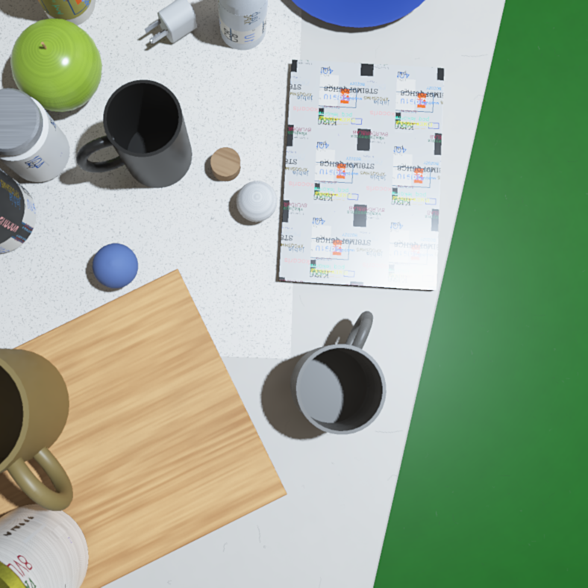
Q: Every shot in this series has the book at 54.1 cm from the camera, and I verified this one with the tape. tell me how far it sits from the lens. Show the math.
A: Distance from the camera ≈ 54.1 cm (from the question)
There's nothing to calculate: the depth is 54.1 cm.
